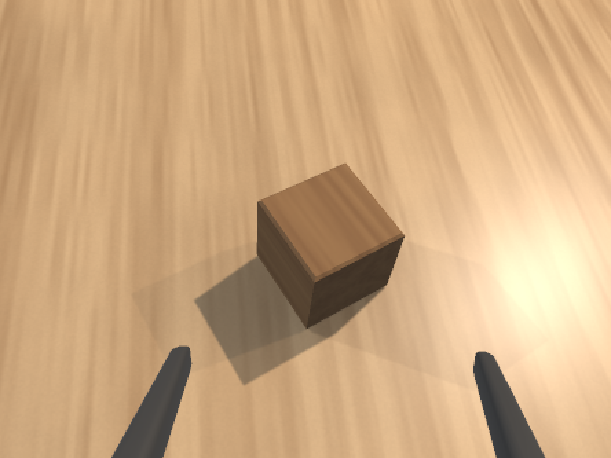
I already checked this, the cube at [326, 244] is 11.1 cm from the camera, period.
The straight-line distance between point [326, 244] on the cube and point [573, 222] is 6.7 cm.
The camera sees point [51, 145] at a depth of 14.5 cm.
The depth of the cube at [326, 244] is 11.1 cm.
